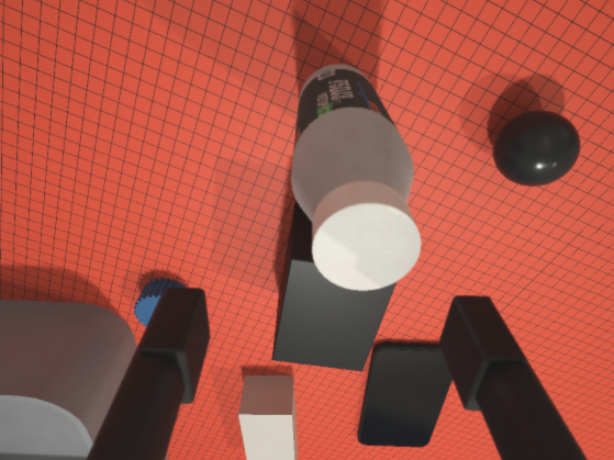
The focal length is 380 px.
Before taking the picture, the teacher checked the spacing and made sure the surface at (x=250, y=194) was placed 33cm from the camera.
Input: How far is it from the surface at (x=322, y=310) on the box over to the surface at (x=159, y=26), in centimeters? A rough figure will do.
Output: 23cm.
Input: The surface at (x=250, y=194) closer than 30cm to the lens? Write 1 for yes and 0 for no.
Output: 0
